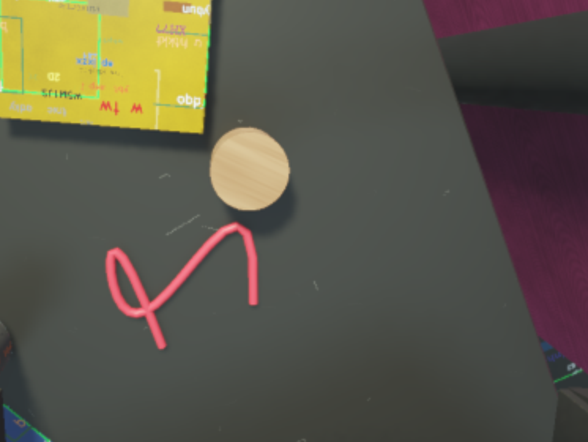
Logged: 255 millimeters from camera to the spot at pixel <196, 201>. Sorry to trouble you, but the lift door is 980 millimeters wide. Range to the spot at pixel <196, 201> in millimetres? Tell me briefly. The camera is 255 mm from the spot at pixel <196, 201>.
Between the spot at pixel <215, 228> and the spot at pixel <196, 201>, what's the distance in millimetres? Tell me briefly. 18 mm
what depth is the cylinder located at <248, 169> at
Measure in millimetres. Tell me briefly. 229 mm from the camera.
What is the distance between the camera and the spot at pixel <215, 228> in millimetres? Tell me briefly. 261 mm from the camera.
